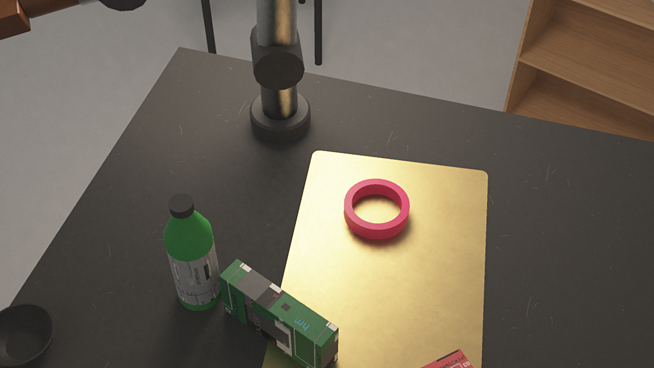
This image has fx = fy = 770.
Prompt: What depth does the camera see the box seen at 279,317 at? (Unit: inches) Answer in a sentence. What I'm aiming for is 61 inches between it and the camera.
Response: It's 38 inches away.

